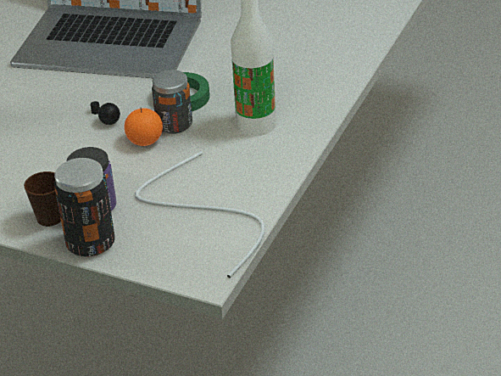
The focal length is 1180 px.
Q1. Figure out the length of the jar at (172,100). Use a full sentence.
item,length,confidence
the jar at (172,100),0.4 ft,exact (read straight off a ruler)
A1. The true length of the jar at (172,100), not its pixel size, is 0.4 ft.

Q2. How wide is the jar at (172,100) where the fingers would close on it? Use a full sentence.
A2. The span of the jar at (172,100) from edge to edge is 0.2 ft.

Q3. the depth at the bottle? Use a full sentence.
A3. The bottle is at a depth of 7.2 ft.

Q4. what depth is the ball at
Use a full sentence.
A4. The camera sees the ball at a depth of 7.6 ft.

